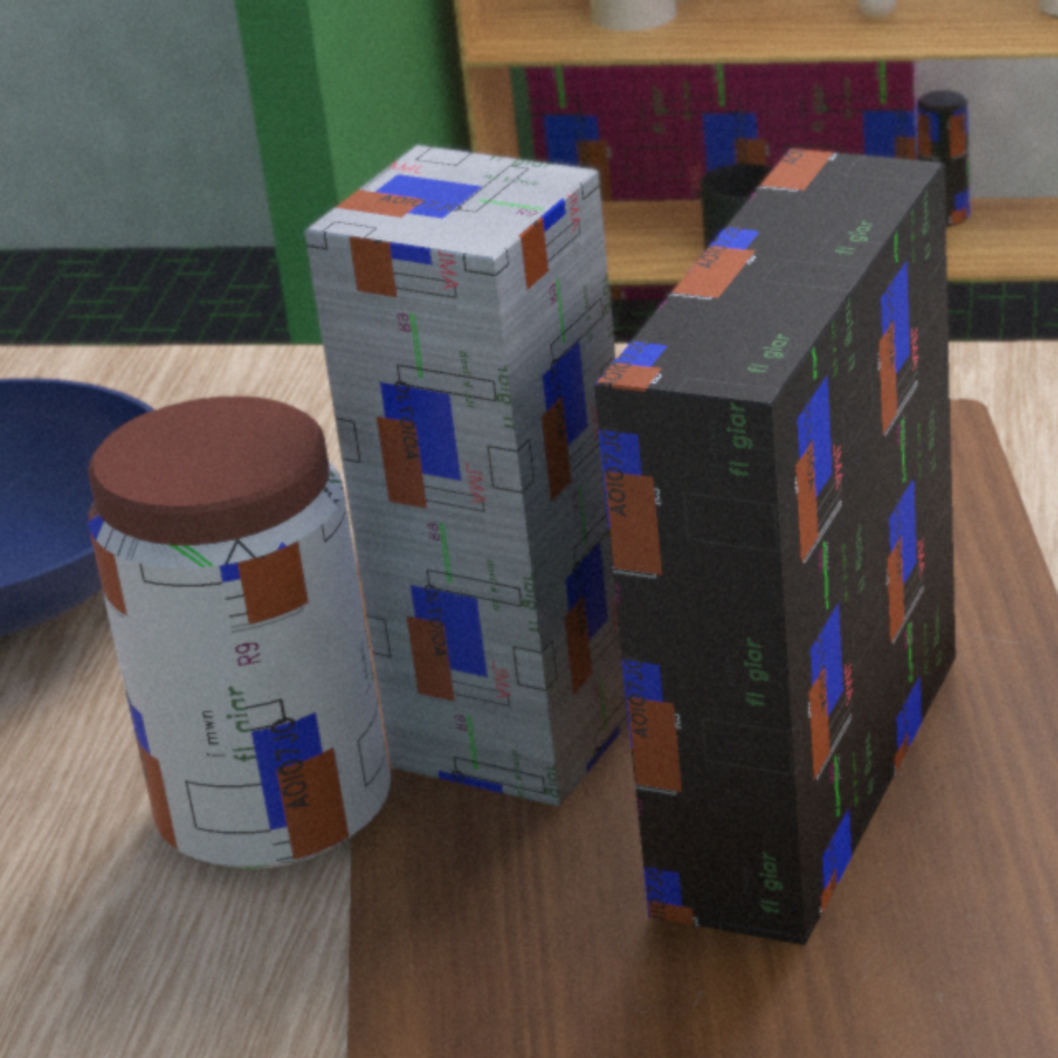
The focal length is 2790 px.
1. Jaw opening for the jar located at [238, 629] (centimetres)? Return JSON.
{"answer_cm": 8.2}
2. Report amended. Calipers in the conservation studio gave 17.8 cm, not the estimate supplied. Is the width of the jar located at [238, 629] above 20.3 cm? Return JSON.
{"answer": false}
